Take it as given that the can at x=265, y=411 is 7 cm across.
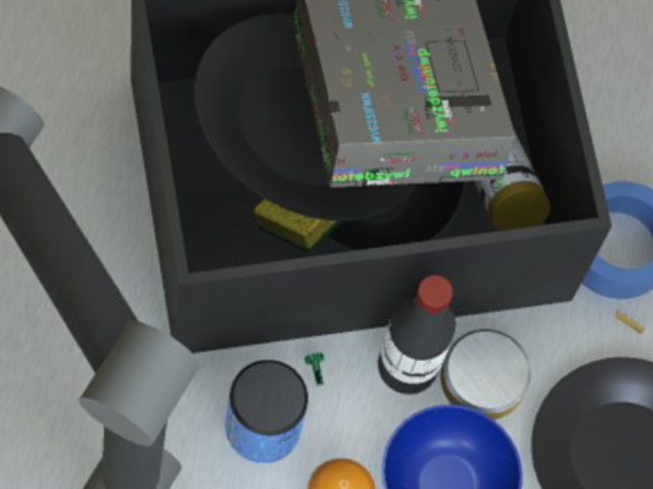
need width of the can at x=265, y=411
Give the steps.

Real span = 7.0 cm, as given
So the width is 7.0 cm.
